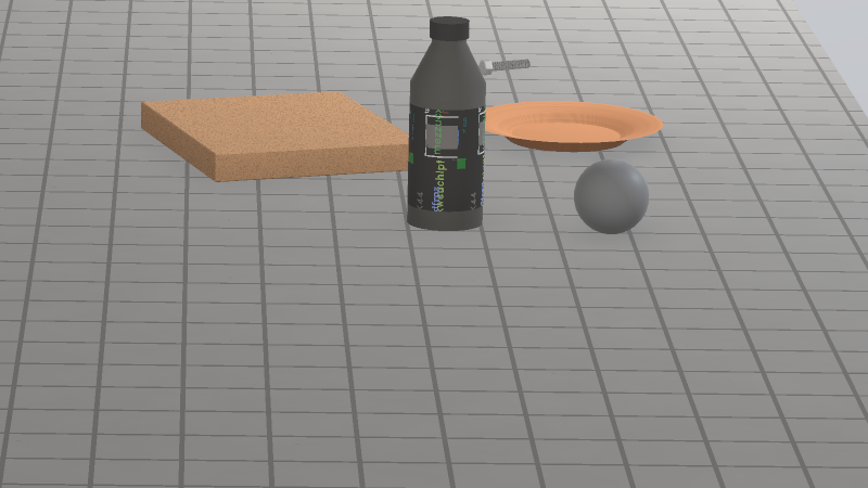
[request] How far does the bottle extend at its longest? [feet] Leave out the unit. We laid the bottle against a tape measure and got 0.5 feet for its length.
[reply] 0.5
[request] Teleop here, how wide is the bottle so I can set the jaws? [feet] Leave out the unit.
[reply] 0.2
